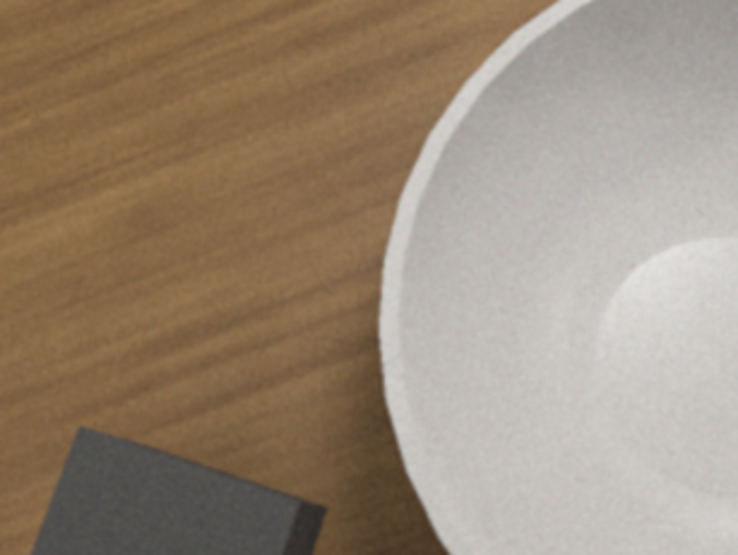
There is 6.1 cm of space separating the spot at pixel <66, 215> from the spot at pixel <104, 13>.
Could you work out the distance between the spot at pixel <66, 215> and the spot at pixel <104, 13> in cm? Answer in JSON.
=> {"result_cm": 6.1}
